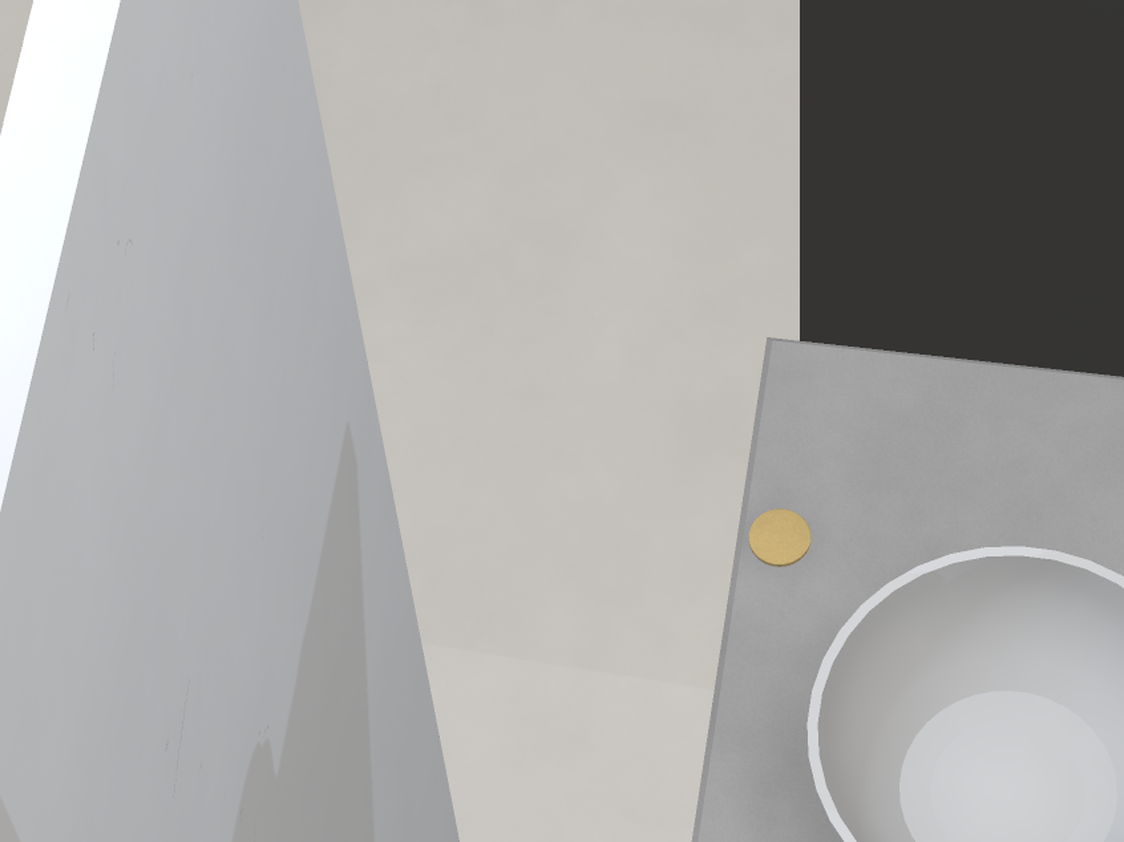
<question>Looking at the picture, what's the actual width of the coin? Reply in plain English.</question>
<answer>It's about 0.02 m across.</answer>
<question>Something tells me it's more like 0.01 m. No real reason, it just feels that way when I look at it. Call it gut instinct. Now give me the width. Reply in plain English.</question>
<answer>About 0.02 m across.</answer>
